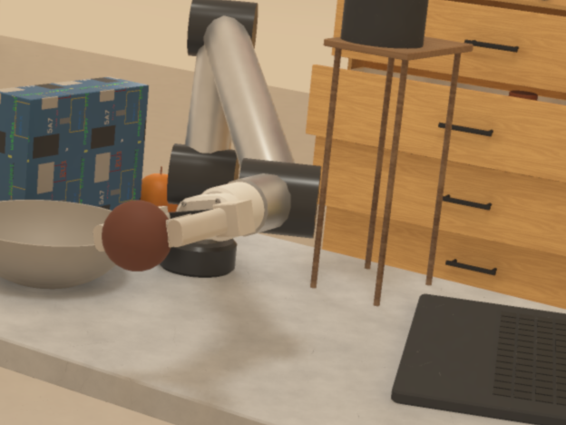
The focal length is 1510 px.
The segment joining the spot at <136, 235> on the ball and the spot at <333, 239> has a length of 2.289 meters.
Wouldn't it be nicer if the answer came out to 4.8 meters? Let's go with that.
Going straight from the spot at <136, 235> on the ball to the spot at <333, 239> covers 2.289 meters.
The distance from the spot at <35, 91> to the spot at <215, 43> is 0.227 meters.
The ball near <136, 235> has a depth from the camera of 1.171 meters.
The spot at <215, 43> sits 1.663 meters from the camera.
